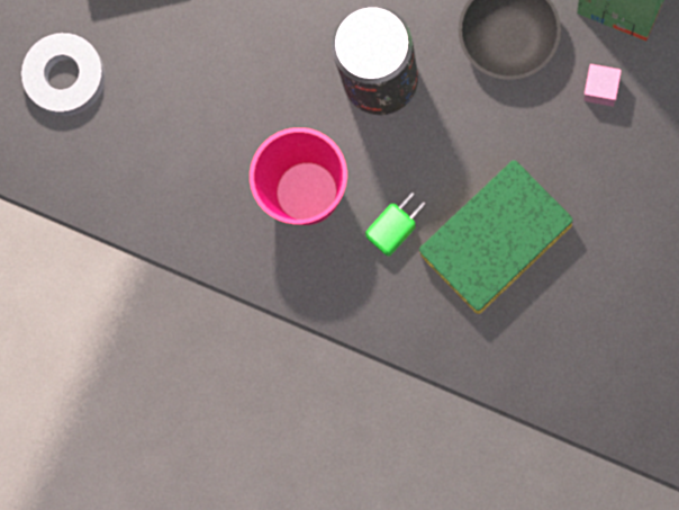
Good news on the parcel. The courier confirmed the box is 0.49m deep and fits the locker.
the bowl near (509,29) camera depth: 1.75m.
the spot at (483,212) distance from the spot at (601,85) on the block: 0.15m.
